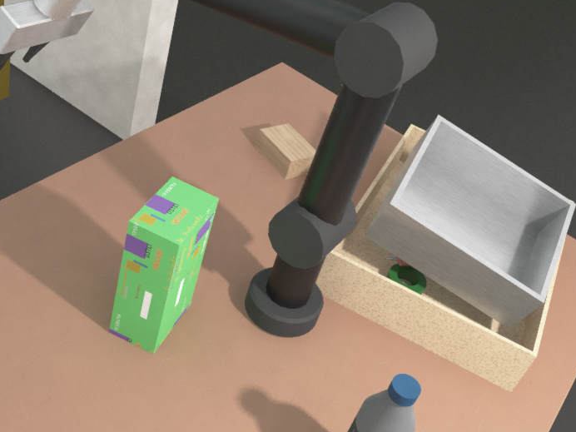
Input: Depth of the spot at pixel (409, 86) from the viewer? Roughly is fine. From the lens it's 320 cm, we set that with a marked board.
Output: 320 cm
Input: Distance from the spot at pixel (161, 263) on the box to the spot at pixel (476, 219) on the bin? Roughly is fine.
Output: About 53 cm
